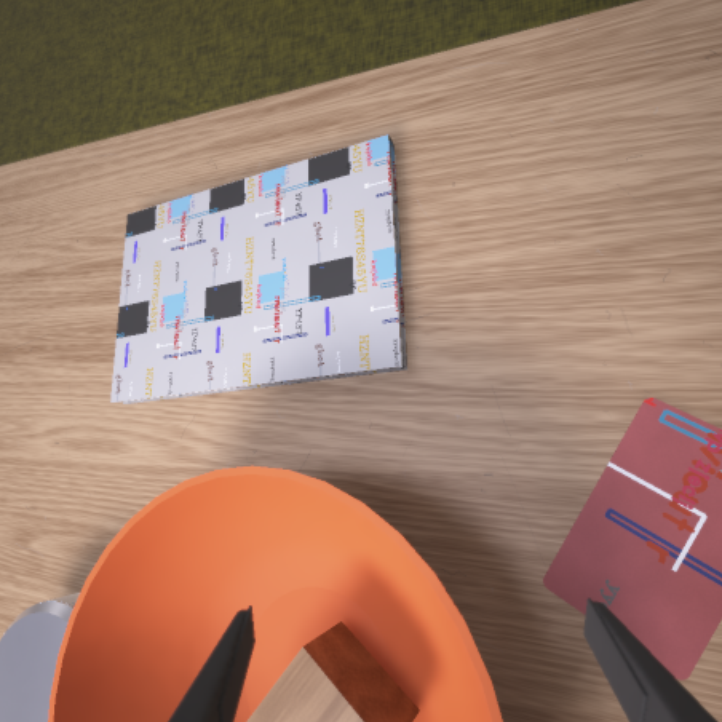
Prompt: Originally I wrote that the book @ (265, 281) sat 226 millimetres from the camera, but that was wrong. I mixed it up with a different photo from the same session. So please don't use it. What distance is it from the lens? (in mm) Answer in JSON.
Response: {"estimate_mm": 266}

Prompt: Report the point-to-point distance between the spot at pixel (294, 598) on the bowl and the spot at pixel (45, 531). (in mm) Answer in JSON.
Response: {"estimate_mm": 181}

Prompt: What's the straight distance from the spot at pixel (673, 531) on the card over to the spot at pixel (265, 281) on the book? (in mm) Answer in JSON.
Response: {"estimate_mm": 216}

